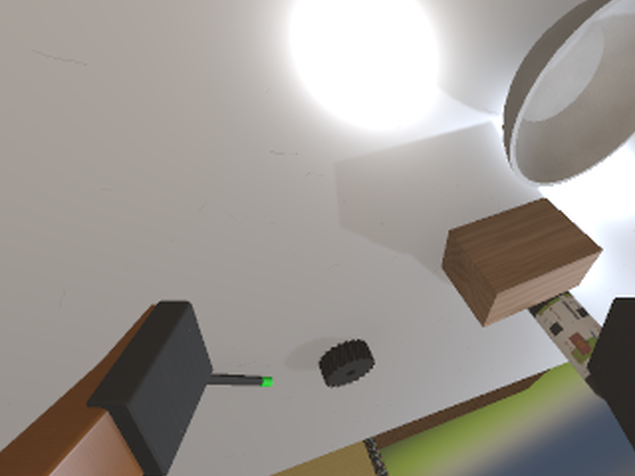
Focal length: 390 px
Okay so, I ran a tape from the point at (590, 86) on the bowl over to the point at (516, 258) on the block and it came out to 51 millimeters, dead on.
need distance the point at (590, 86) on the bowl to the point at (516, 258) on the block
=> It comes to 51 millimeters.
